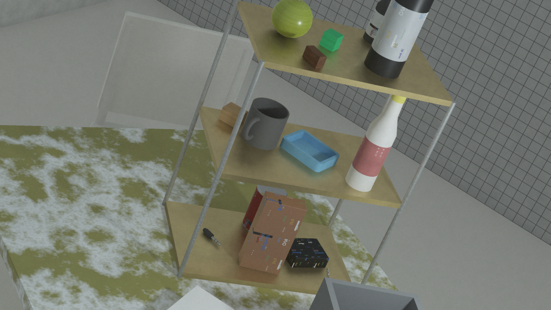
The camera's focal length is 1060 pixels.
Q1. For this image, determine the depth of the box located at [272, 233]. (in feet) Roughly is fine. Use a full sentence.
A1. Seen from the camera, the box located at [272, 233] lies at a depth of 7 feet.

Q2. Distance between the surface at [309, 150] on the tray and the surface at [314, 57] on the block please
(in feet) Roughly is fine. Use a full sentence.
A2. The distance from the surface at [309, 150] on the tray to the surface at [314, 57] on the block is 1 foot.

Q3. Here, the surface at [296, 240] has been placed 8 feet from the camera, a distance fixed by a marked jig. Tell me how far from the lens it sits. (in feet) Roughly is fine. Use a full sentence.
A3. The z-distance from the camera to the surface at [296, 240] is 8 feet.

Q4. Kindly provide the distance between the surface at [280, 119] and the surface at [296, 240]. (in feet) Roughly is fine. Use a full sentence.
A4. The distance from the surface at [280, 119] to the surface at [296, 240] is 1 foot.

